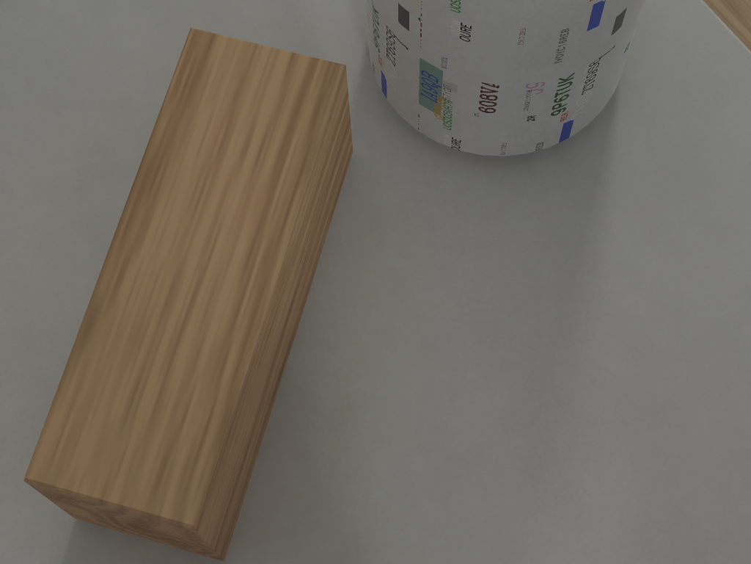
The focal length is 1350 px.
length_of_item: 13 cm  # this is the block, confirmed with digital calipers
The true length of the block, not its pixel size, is 13 cm.
